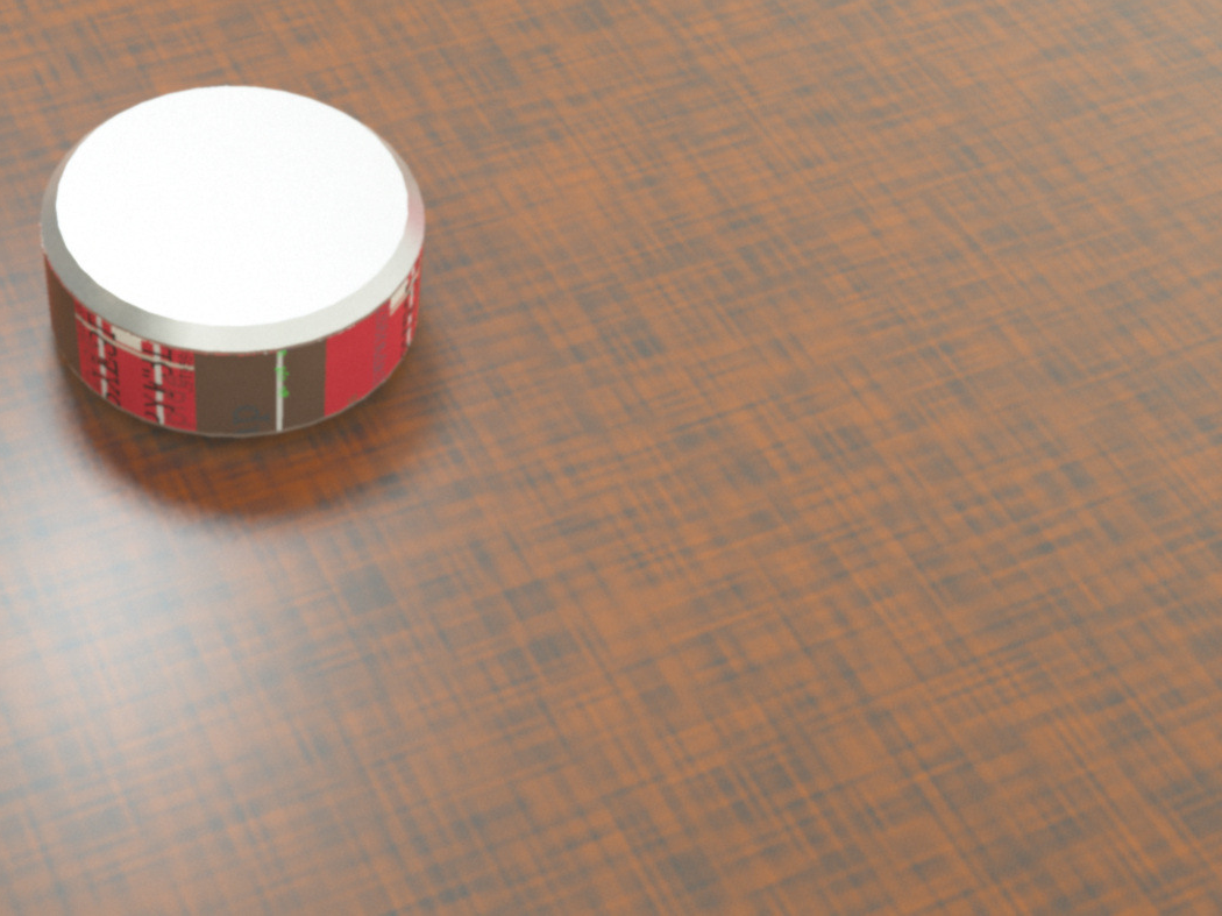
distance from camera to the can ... 48 cm
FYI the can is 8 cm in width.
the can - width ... 8 cm
